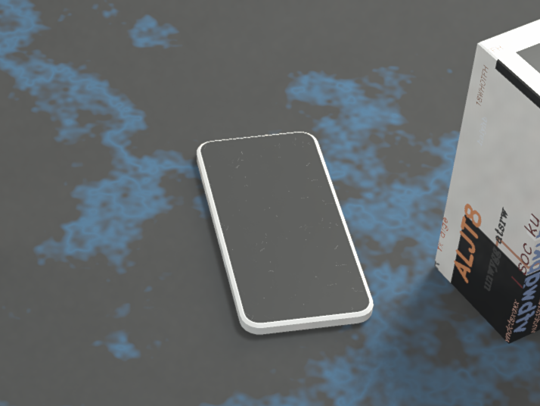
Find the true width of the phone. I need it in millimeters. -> ~72 mm.
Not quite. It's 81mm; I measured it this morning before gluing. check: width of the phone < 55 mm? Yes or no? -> No.
